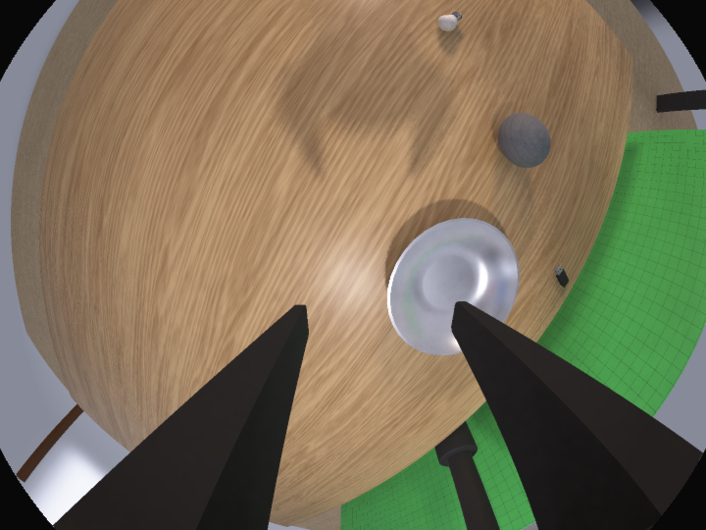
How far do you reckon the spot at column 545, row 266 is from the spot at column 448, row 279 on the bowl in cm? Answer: Approximately 16.9 centimeters
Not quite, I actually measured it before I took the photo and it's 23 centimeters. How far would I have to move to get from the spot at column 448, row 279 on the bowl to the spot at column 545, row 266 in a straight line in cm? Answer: 23 centimeters
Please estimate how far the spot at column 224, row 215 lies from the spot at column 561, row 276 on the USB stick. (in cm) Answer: Approximately 66 centimeters
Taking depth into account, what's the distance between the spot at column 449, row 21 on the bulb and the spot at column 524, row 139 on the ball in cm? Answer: Approximately 24.4 centimeters
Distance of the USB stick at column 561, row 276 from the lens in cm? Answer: Approximately 39 centimeters
